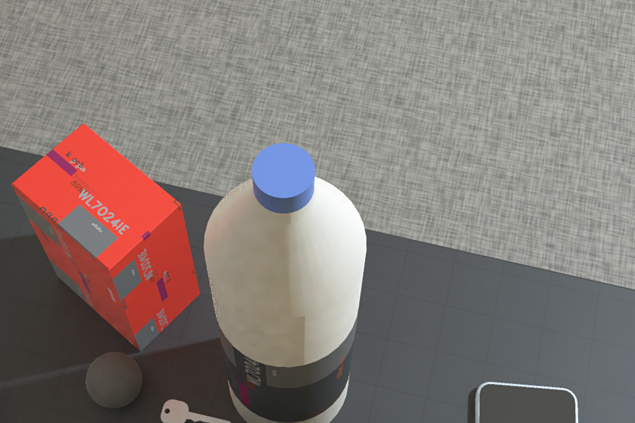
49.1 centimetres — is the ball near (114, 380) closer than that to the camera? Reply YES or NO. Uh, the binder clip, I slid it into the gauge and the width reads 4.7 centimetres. NO
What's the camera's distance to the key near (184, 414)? 75.5 centimetres
